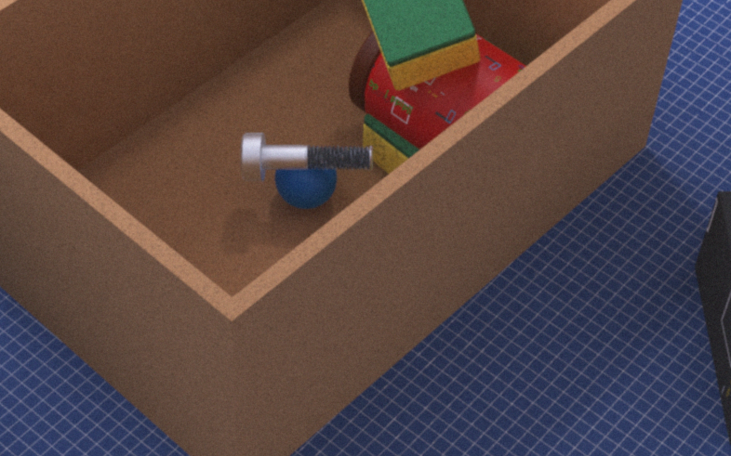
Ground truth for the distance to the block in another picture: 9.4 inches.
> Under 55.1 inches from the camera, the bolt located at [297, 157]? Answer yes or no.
yes
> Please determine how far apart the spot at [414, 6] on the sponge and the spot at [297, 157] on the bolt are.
about 4.6 inches
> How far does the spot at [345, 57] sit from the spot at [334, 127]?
about 2.7 inches
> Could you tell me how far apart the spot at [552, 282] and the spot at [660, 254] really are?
about 3 inches
